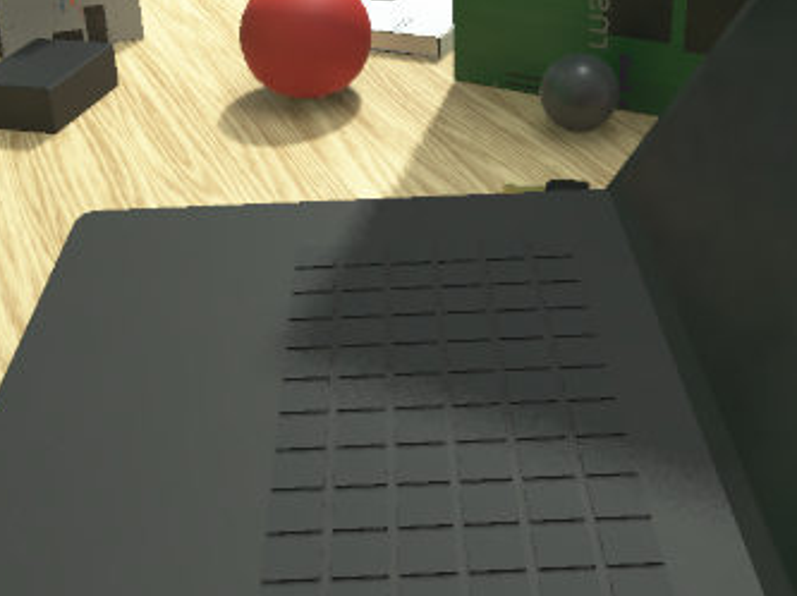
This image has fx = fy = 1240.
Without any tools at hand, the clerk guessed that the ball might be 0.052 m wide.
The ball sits 0.608 m from the camera.
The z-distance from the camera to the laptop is 0.413 m.
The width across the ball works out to 0.038 m.
